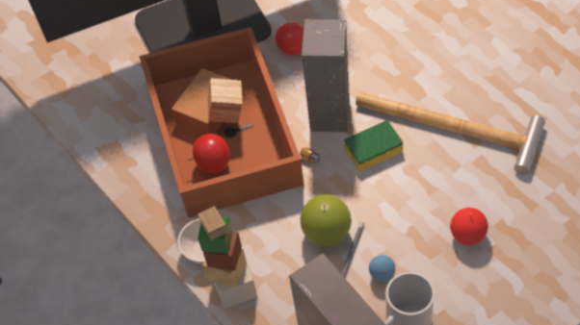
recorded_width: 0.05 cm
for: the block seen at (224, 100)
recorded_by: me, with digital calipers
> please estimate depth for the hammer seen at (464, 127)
1.63 metres
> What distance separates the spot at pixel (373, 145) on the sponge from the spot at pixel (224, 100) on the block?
0.26 metres
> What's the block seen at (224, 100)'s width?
About 0.05 metres, going by the photo. Is 0.05 cm a typo?
